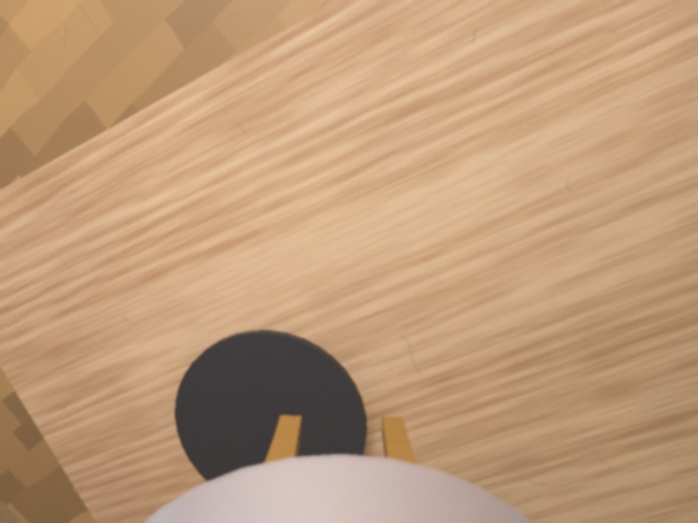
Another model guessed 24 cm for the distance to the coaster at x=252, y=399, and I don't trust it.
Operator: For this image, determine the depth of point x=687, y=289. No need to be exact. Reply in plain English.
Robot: Close to 17 cm.
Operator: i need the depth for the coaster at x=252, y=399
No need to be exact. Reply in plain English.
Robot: That's 19 cm.
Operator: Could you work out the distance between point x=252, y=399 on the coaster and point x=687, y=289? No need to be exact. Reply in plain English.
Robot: About 18 cm.
